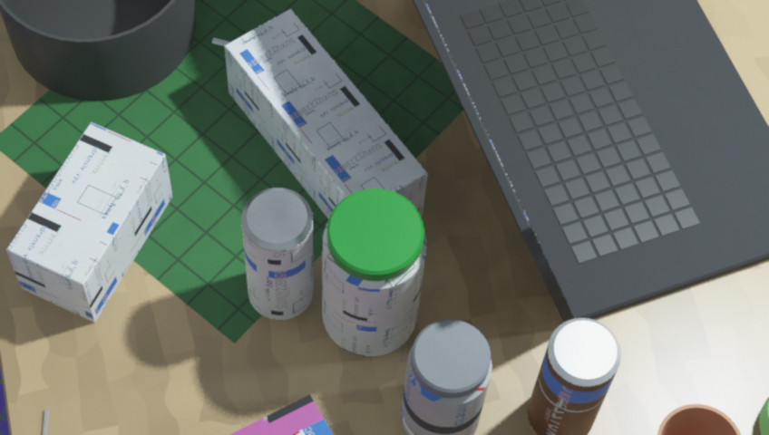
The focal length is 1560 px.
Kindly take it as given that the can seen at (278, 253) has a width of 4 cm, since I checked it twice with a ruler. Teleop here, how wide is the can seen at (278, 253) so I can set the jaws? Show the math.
Actual span = 4.0 cm (as stated)
No estimate is needed, so the answer is 4.0 cm.
